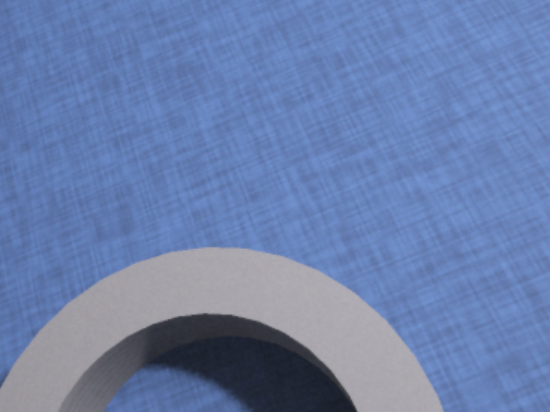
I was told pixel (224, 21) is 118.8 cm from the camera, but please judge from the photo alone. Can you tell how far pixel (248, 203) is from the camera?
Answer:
20.1 cm
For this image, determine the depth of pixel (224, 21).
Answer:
22.8 cm
